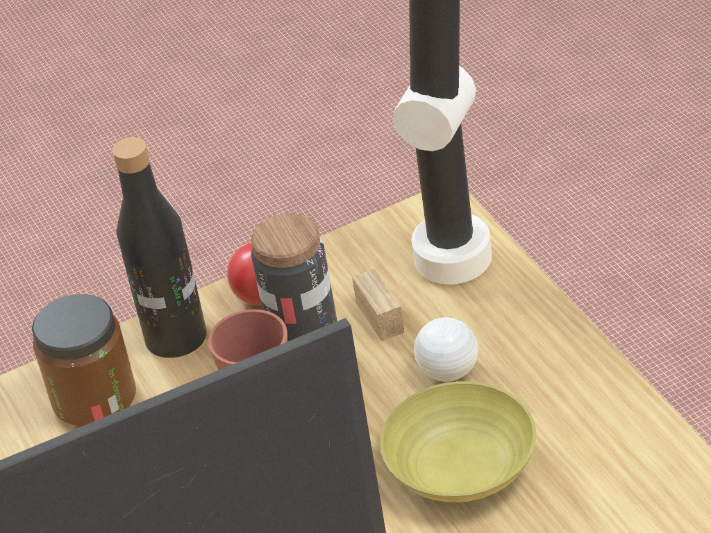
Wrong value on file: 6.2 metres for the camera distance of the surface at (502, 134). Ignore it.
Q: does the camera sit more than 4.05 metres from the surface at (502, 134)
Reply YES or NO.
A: NO
